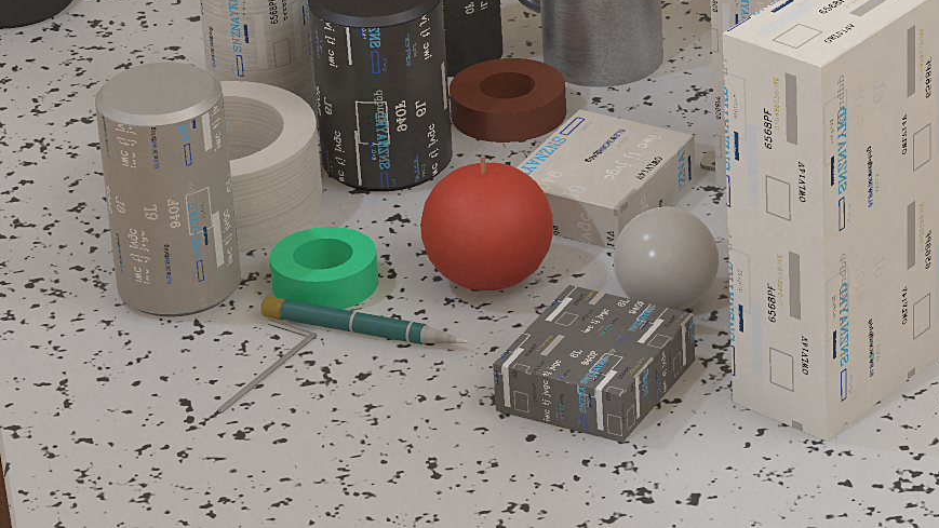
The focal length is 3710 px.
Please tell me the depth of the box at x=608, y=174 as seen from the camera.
approximately 203 cm
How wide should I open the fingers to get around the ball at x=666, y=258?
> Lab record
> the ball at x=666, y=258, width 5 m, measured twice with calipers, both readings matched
5 m can't be right. It looks like about 5 cm.
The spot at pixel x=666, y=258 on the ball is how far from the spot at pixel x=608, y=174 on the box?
approximately 12 cm
